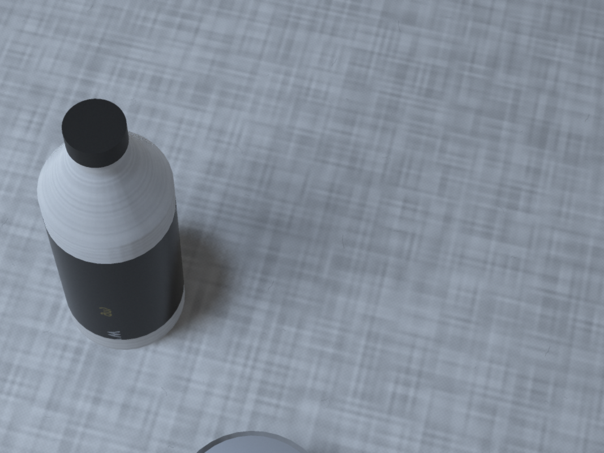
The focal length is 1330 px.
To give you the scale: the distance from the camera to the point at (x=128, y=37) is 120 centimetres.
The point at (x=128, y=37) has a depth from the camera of 120 centimetres.
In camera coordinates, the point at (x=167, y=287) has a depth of 100 centimetres.
